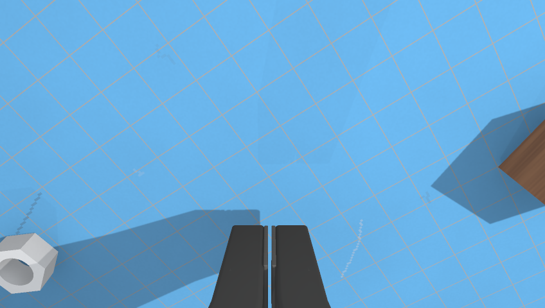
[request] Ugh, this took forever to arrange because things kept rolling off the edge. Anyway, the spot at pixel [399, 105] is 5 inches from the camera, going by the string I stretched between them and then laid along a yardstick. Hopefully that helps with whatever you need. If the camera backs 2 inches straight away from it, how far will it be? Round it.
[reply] 7 inches
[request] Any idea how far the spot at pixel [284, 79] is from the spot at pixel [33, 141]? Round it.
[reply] 3 inches
